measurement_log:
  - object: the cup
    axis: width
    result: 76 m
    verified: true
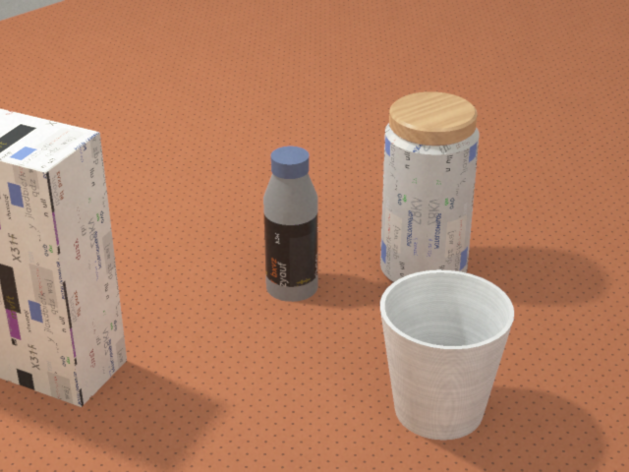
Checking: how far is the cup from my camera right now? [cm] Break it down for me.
76 m can't be right, so I'll go by the picture.
Real size ≈ 7.6 cm
Opposite edges: (387, 354), (501, 354)
Size in the image = 501 − 387 = 114 px
Focal length ≈ 1110 px
Depth = focal length × real size / size in the image = 1110 × 7.6 / 114 = 74.0 cm
